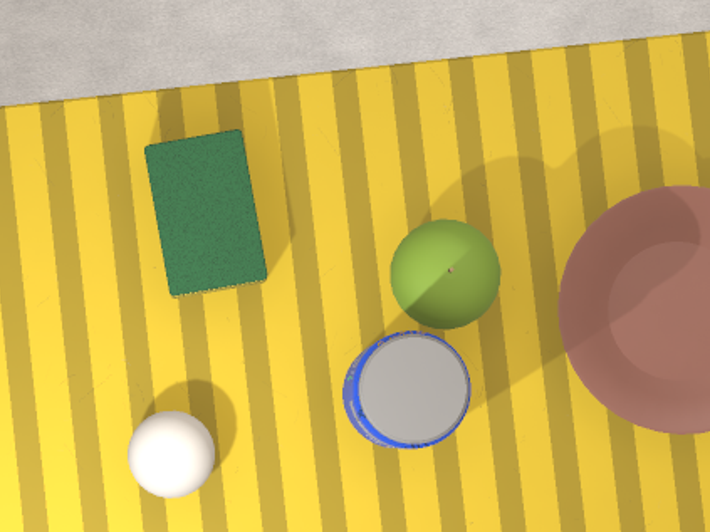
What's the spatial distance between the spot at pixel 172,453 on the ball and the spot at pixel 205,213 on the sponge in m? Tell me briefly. The distance is about 0.16 m.
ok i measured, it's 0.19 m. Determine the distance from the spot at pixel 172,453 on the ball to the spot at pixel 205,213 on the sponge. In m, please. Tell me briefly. It comes to 0.19 m.
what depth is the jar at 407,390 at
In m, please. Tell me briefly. It's 1.74 m away.
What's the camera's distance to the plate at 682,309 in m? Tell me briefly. Depth: 1.93 m.
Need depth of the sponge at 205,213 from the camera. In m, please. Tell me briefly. It's 1.87 m away.
